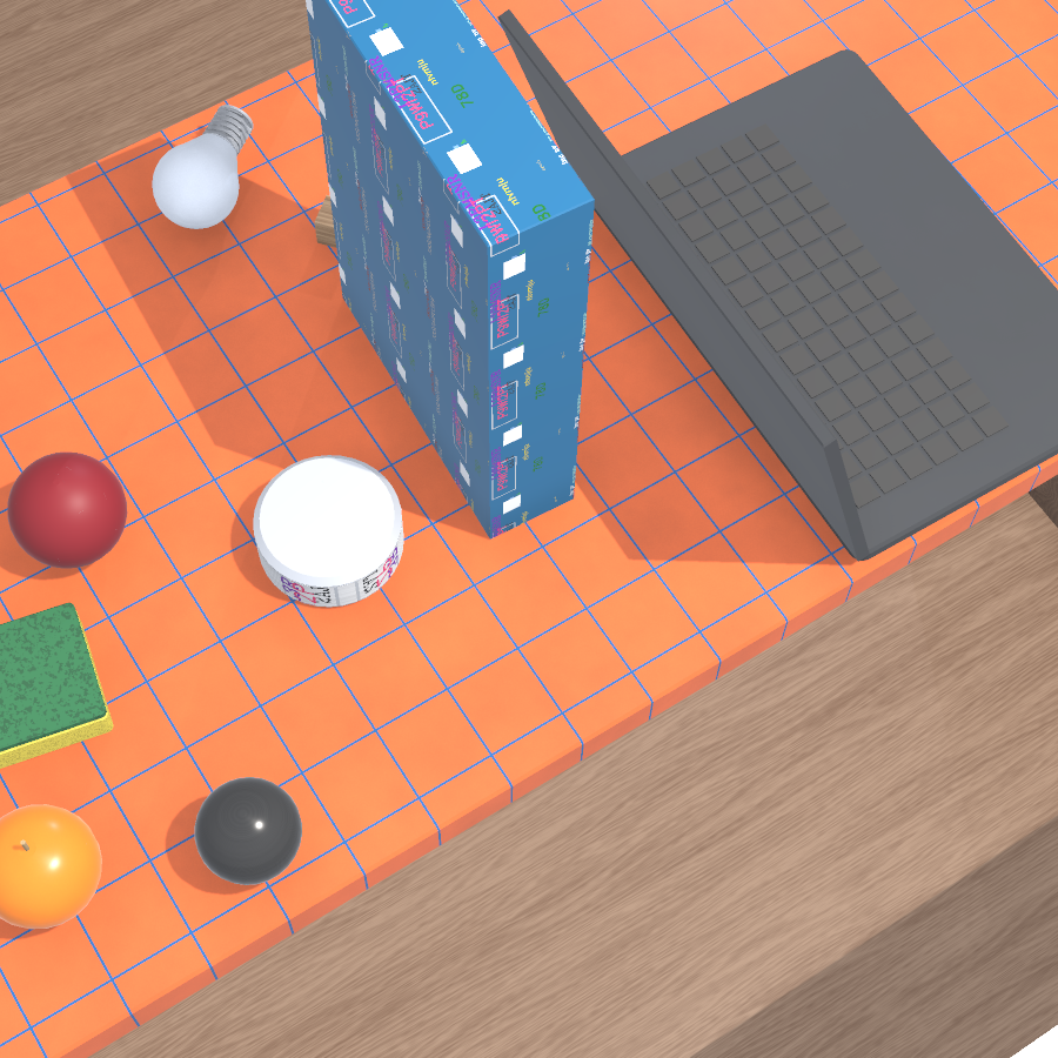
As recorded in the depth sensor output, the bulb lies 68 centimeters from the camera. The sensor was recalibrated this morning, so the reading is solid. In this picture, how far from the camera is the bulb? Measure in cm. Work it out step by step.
Distance from the camera ≈ 68.0 cm (from the question)
So the depth is 68.0 cm.
